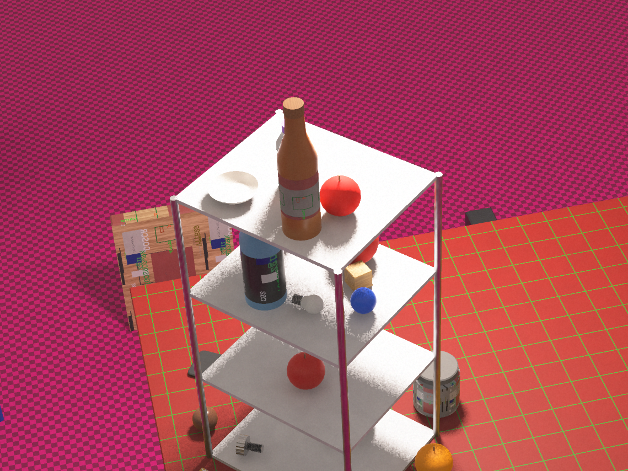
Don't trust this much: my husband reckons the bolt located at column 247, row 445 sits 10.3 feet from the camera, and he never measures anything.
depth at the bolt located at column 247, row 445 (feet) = 8.8
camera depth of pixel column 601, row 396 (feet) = 9.1
